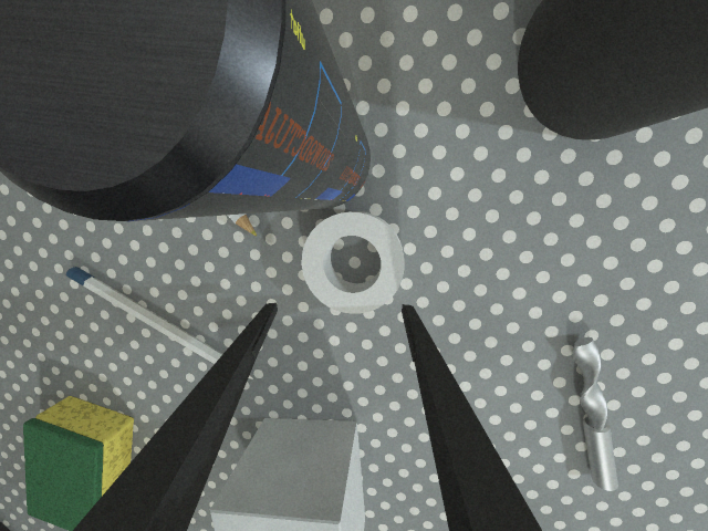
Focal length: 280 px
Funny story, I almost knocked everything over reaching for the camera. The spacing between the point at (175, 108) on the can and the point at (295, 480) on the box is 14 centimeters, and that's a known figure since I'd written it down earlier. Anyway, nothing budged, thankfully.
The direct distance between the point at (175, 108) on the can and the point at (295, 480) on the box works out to 14 centimeters.
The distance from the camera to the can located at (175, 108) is 2.4 centimeters.
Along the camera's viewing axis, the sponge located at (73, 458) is 15 centimeters out.
